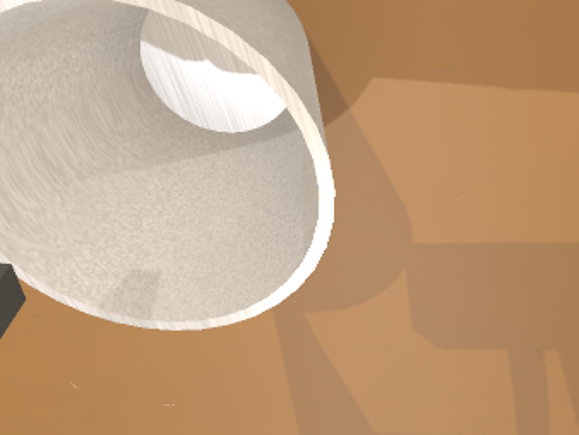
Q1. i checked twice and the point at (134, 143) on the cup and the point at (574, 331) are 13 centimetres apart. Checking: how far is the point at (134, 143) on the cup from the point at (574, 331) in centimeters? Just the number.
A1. 13

